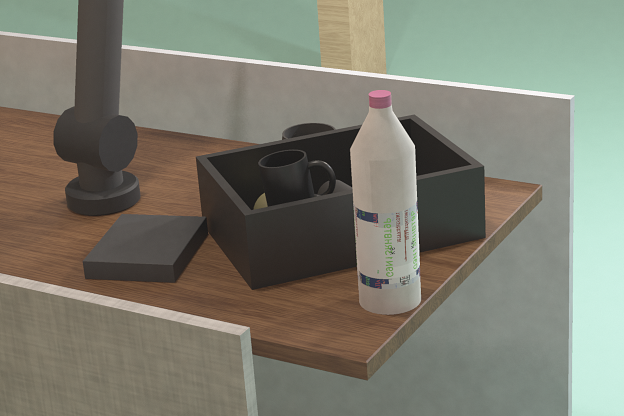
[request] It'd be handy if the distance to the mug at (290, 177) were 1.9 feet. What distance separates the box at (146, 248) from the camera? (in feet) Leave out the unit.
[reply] 7.1
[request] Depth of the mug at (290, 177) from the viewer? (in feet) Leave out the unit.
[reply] 6.9
